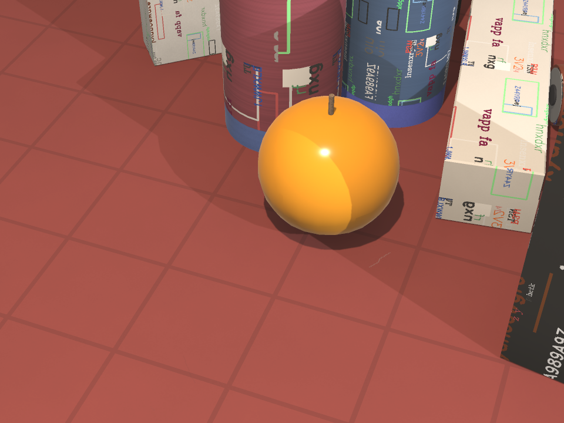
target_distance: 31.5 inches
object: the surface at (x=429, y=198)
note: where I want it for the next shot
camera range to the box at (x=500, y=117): 18.2 inches
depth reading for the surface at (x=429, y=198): 18.7 inches
